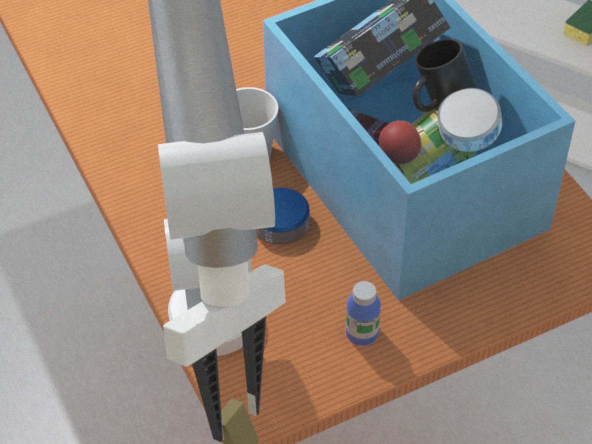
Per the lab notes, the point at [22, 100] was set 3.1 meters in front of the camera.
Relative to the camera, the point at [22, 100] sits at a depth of 3.1 meters.
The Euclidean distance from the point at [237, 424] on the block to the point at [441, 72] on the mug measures 0.62 meters.
